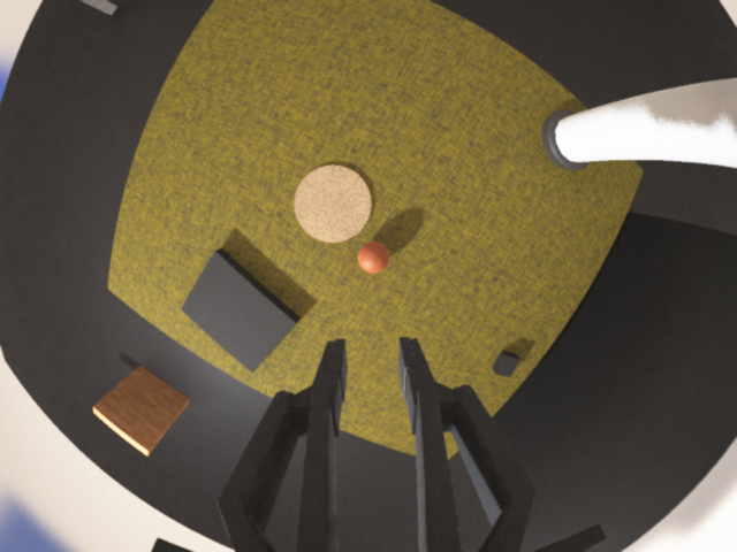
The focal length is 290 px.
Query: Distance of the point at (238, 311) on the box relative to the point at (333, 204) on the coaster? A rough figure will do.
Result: About 0.2m.
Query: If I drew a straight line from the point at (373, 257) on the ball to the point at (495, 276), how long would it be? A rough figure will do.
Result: About 0.18m.
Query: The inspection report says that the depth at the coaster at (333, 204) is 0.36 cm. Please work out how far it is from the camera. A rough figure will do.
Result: Roughly 0.36m. The 0.36 cm figure must have the wrong number or unit.
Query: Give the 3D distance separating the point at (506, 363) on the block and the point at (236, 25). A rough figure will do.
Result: About 0.67m.
